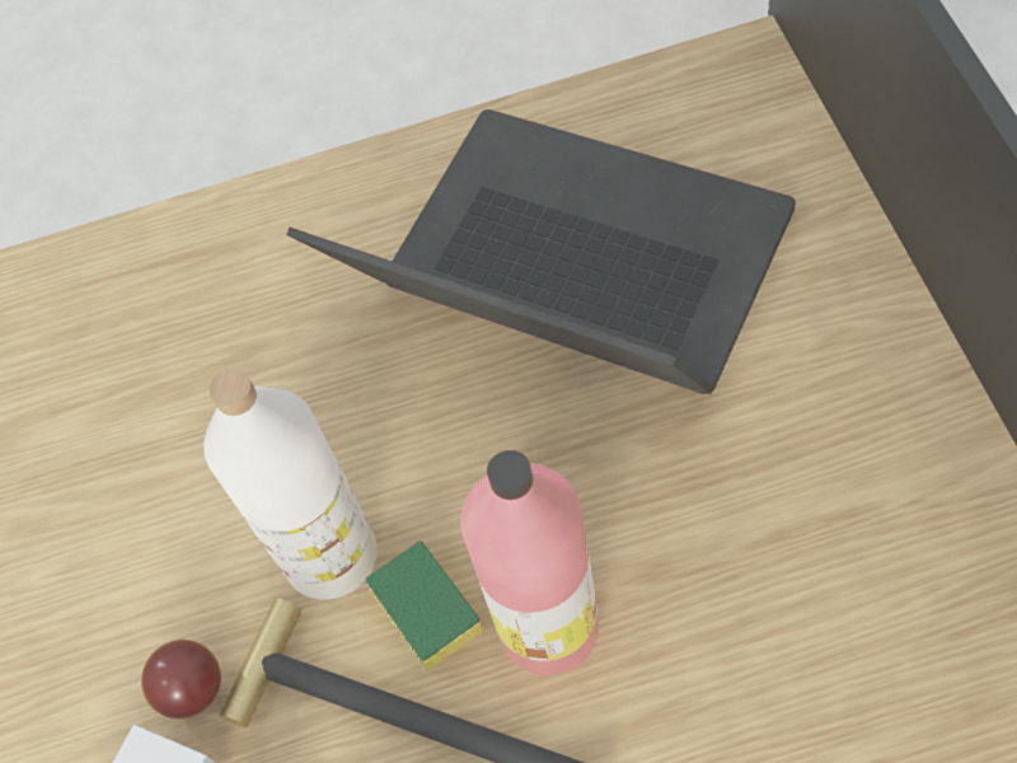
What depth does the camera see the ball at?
approx. 1.103 m

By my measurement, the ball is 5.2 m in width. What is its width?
Roughly 0.065 m. The 5.2 m figure must have the wrong number or unit.

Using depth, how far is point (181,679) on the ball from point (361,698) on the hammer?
approx. 0.151 m

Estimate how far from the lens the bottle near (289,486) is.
approx. 1.002 m

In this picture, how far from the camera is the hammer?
approx. 1.116 m

